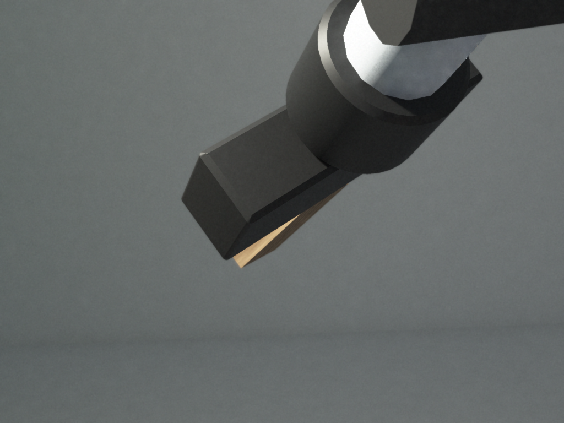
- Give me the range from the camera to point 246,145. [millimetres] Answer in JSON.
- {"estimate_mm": 390}
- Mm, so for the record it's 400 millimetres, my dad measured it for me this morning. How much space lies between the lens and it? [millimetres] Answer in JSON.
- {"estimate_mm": 400}
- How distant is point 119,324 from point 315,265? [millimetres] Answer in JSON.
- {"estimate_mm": 872}
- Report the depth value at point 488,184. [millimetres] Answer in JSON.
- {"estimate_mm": 3136}
